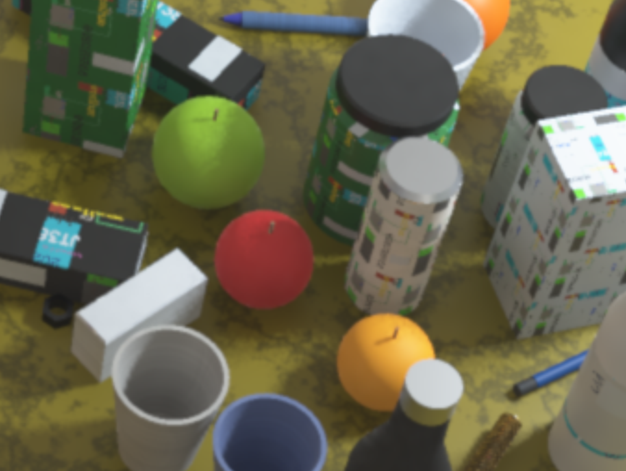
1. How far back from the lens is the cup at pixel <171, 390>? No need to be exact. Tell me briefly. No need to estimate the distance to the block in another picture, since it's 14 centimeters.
Close to 129 centimeters.
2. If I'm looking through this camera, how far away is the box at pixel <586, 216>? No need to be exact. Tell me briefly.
It's roughly 129 centimeters from the lens.
